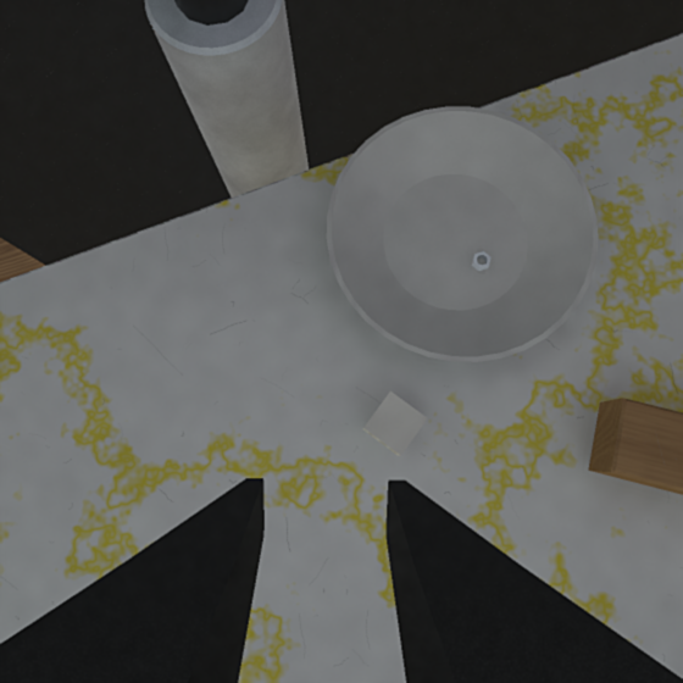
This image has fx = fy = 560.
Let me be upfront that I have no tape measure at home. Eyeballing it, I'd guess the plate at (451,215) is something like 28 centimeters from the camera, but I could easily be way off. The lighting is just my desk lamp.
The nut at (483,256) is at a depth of 33.5 centimeters.
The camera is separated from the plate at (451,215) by 34.4 centimeters.
